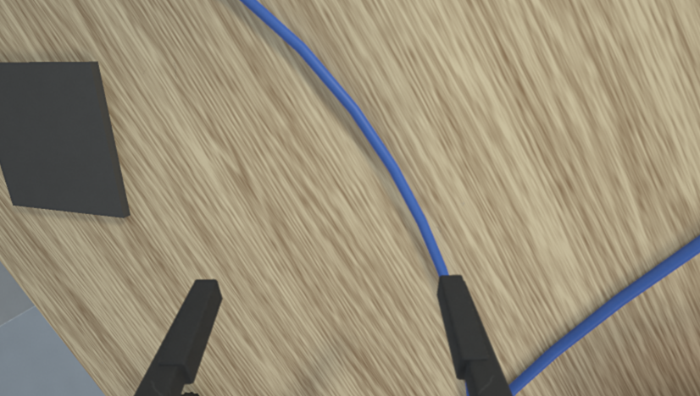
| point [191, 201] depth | 22.6cm |
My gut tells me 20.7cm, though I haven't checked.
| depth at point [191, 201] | 22.6cm |
